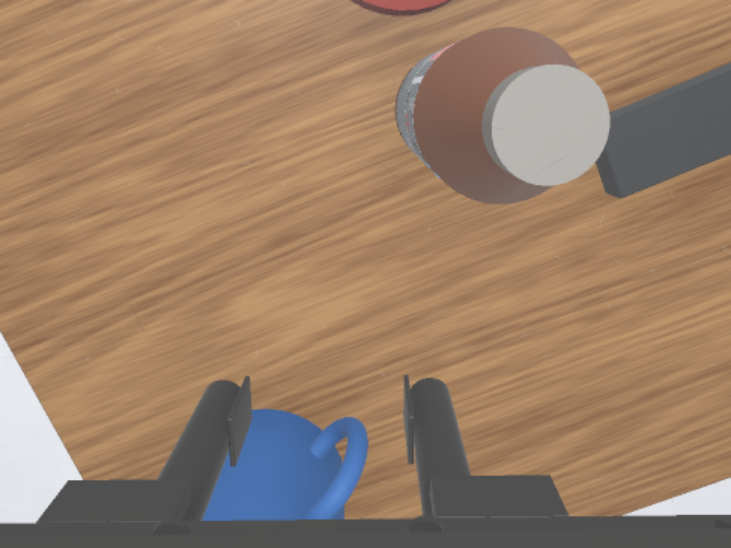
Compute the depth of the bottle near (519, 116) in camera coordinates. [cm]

Approximately 16.6 cm

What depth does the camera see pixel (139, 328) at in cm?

Approximately 36.3 cm

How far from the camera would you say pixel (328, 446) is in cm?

Approximately 35.1 cm

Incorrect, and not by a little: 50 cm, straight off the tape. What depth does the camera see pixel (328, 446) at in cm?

50 cm

